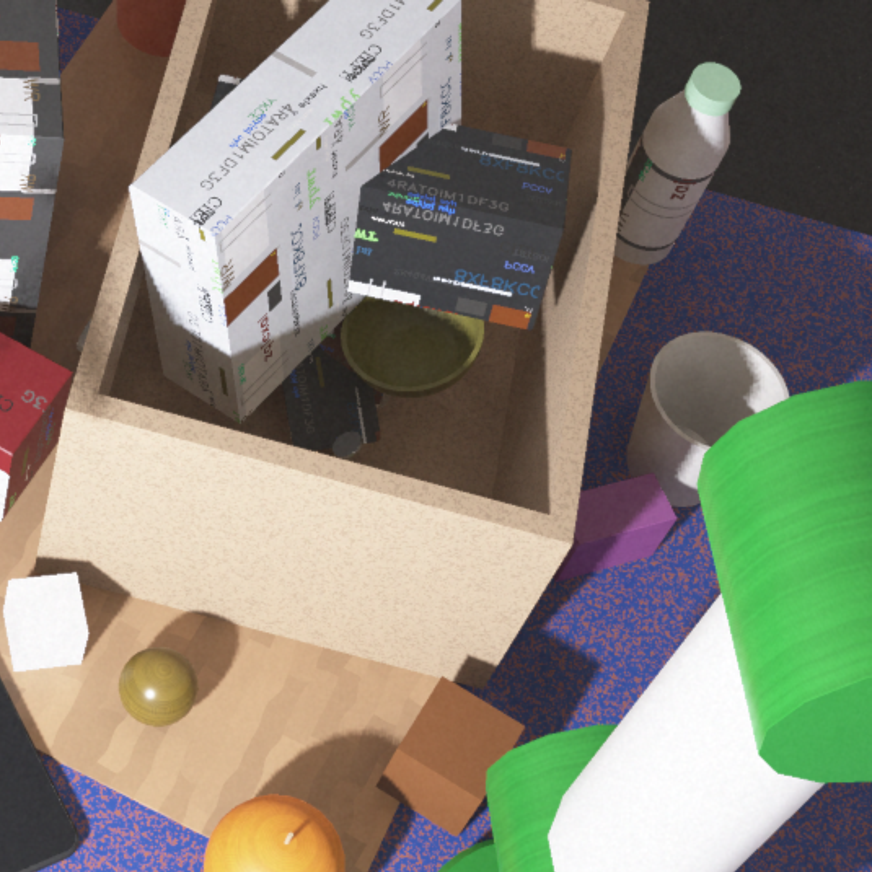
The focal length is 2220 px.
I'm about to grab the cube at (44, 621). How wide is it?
about 4.1 centimetres
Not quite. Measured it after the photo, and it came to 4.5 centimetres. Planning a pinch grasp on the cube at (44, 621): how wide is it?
4.5 centimetres
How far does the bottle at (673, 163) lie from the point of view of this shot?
about 148.6 centimetres
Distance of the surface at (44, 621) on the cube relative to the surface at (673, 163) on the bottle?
about 53.2 centimetres
